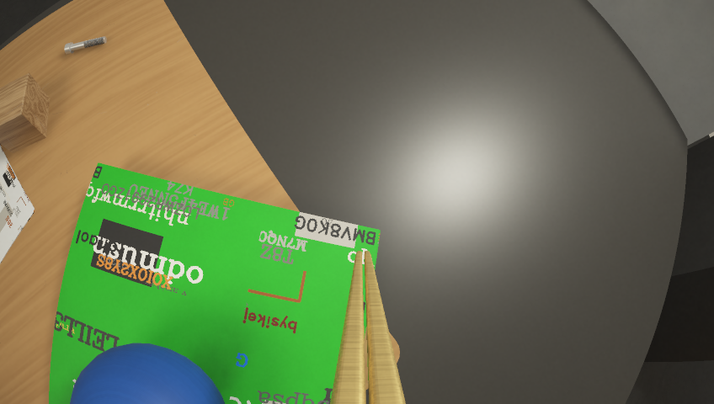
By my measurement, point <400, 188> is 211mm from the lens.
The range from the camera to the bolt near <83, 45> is 175mm.
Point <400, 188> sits 211mm from the camera.
